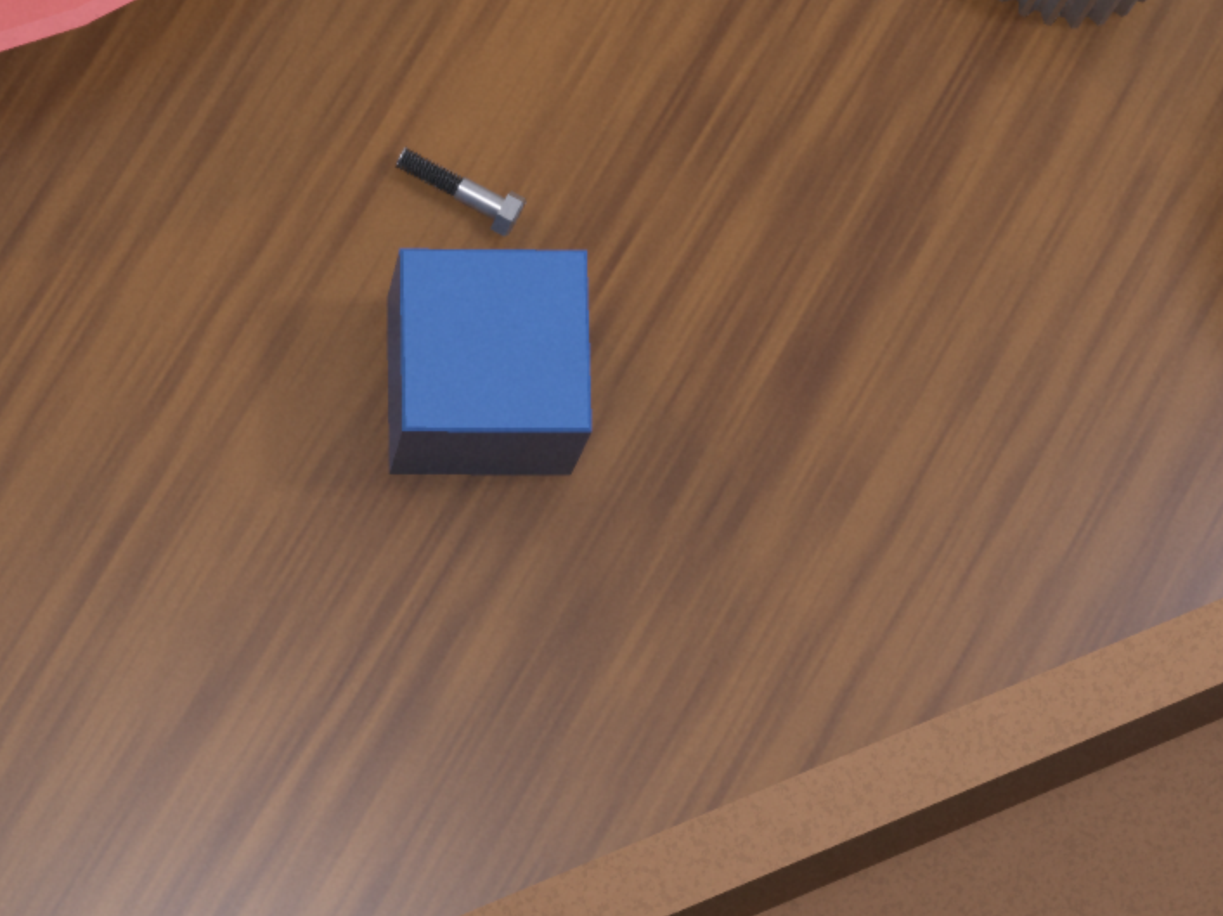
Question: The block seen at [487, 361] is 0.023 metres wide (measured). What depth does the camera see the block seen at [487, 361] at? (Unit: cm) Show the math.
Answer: Physical size ~ 2.3 cm (given)
Edges: (388, 361), (589, 361)
Size in the image = 589 - 388 = 201 px
Focal length ~ 4170 px
Depth = focal length * physical size / size in the image = 4170 * 2.3 / 201 = 47.7 cm
